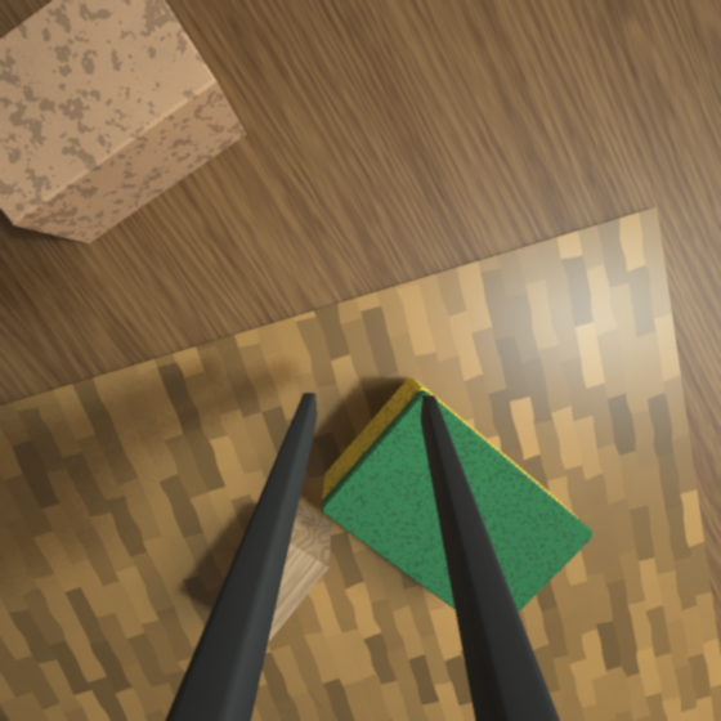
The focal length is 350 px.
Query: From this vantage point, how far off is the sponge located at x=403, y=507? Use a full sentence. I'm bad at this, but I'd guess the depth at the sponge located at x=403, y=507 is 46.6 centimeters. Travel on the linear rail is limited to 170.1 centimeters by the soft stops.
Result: The camera sees the sponge located at x=403, y=507 at a depth of 14.4 centimeters.
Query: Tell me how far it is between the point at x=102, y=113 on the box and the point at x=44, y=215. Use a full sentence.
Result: Between the point at x=102, y=113 on the box and the point at x=44, y=215, the distance is 4.1 centimeters.
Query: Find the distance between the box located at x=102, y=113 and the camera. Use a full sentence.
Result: Along the camera's viewing axis, the box located at x=102, y=113 is 11.2 centimeters out.
